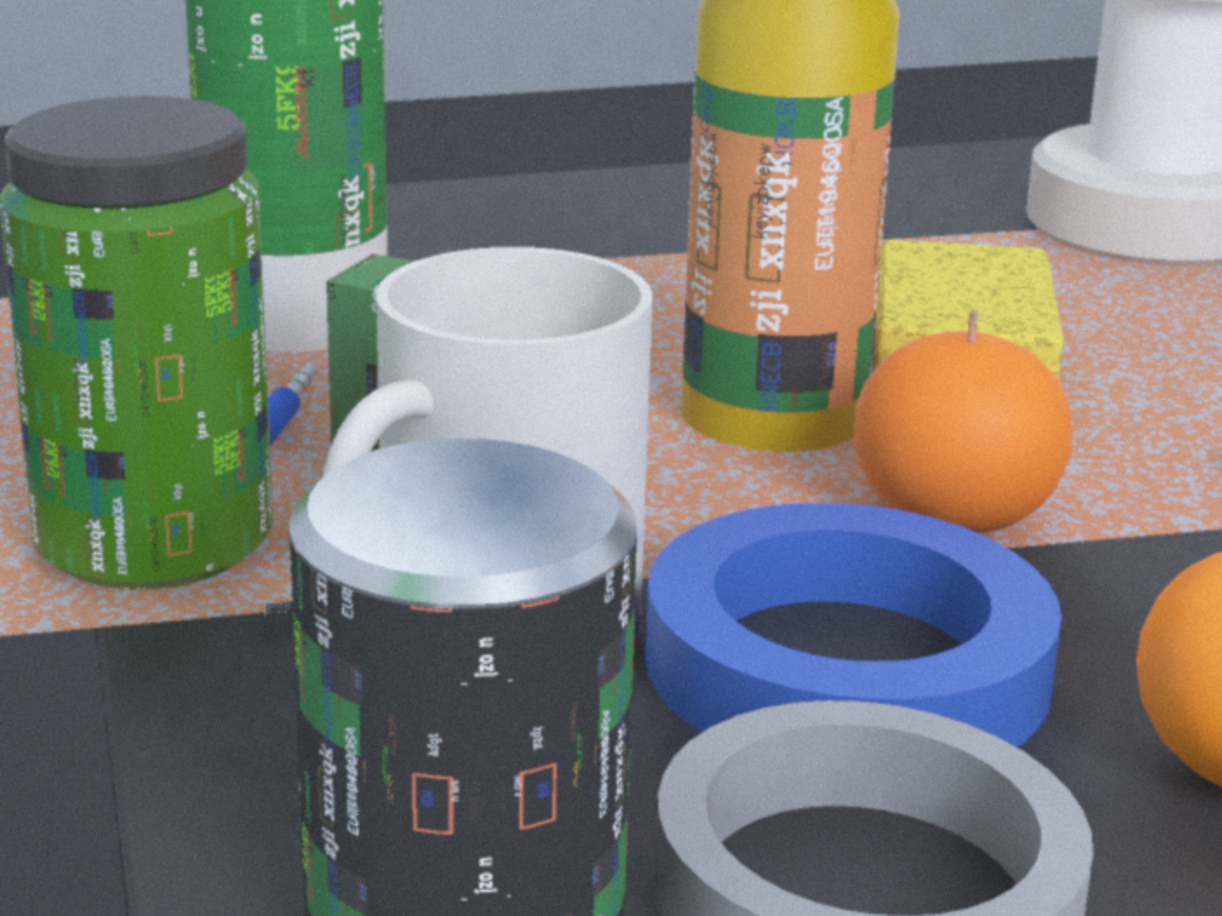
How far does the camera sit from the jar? 594 millimeters
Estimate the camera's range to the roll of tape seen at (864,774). 518 millimeters
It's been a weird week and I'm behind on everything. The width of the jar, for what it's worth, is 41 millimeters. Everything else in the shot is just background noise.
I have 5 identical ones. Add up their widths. 205 millimeters
